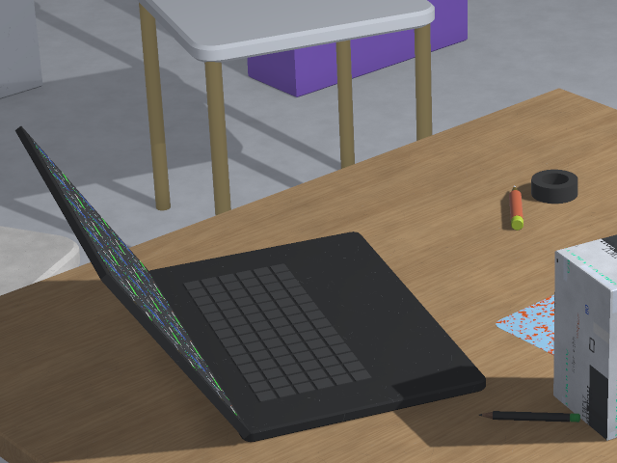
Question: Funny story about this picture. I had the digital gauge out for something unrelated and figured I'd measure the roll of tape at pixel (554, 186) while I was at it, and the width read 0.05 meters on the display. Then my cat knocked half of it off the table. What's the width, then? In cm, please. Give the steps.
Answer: Actual span ≈ 5.0 cm (as stated)
So the width is 5.0 cm.
